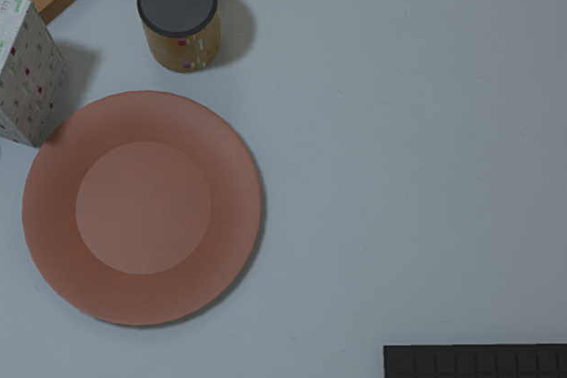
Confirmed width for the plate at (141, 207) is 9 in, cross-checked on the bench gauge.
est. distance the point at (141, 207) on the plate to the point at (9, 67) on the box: 8 in
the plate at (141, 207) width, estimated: 9 in
